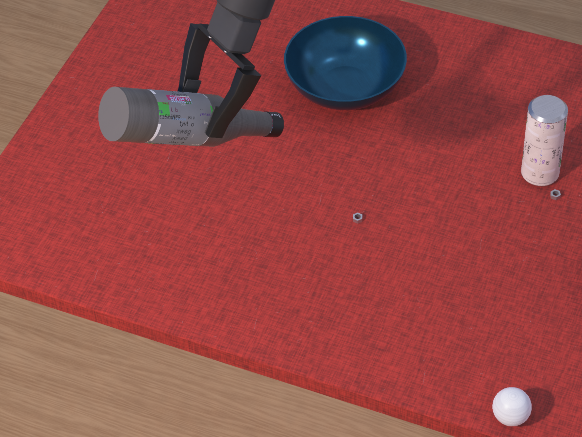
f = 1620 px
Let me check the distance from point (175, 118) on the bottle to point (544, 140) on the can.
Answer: 0.61 meters.
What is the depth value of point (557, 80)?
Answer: 2.4 meters.
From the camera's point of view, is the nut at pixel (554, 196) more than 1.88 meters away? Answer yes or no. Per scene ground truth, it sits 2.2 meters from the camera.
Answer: Yes.
